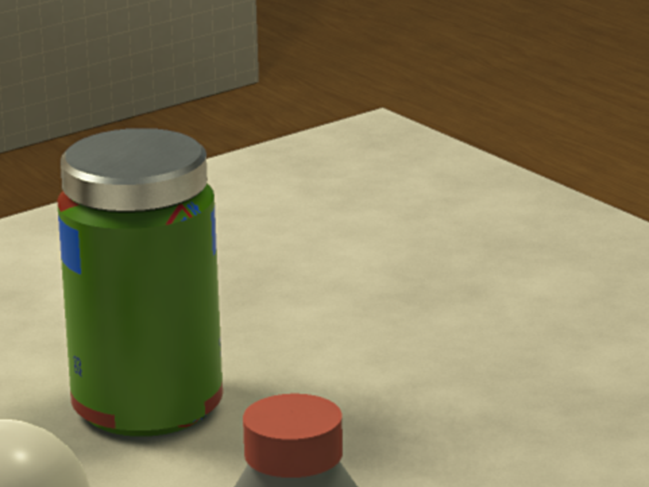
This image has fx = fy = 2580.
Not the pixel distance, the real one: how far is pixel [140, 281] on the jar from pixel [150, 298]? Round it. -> About 1 centimeter.
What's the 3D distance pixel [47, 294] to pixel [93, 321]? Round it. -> About 16 centimeters.
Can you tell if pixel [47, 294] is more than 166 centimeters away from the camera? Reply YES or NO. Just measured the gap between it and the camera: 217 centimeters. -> YES.
